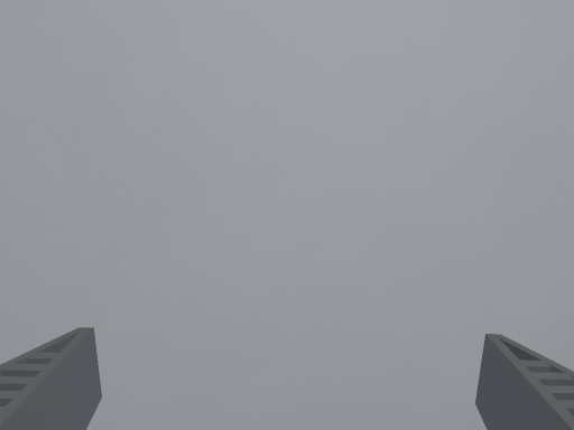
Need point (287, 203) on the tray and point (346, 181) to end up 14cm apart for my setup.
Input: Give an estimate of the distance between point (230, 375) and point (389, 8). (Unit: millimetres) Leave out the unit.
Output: 101
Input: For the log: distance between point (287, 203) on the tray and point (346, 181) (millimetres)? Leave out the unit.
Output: 15
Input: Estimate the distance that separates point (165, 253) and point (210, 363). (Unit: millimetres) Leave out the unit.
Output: 34
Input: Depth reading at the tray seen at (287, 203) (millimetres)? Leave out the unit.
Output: 121
